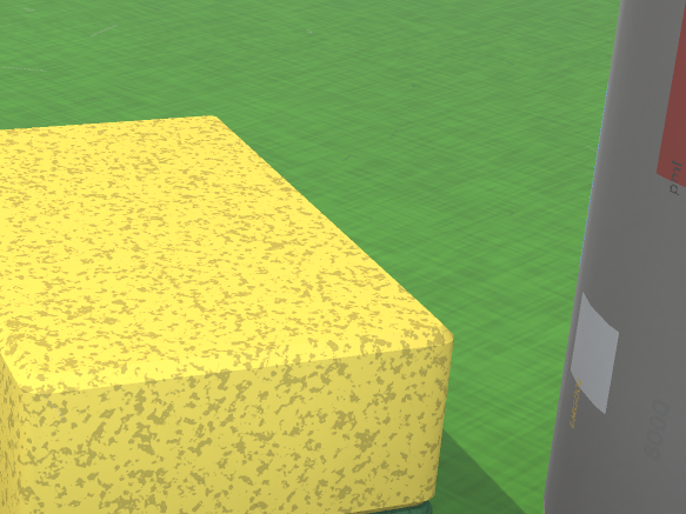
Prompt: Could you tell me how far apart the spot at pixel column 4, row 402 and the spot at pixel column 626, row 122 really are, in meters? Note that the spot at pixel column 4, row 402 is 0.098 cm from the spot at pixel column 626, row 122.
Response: I think there's been a mix-up: it looks like 0.098 m, not 0.098 cm.

